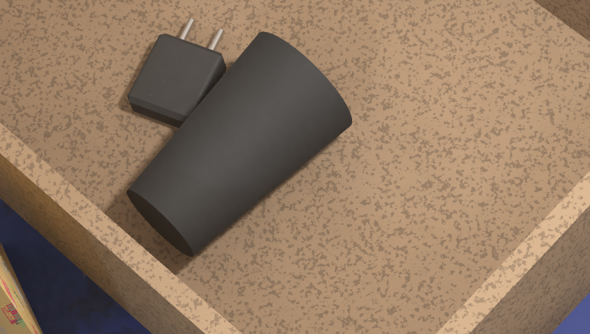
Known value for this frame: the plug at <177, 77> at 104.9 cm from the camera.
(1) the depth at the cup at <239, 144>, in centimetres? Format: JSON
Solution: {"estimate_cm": 98.2}
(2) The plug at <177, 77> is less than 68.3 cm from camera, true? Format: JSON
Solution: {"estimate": false}
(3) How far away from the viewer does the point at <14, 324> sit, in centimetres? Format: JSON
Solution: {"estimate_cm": 91.7}
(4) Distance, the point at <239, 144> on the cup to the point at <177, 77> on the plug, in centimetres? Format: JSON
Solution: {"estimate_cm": 8.3}
